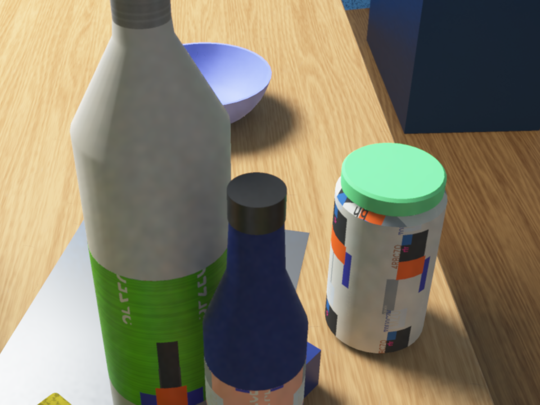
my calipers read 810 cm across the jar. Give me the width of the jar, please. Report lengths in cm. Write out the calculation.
810 cm can't be right, so I'll go by the picture.
Distance from the camera ~ 56.4 cm
Edges: (331, 239), (436, 256)
Size in pixels = sqrt((436 - 331)**2 + (256 - 239)**2) = 106 px
Focal length ~ 780 px
Physical size = distance from the camera * size in pixels / focal length = 56.4 * 106 / 780 = 7.7 cm
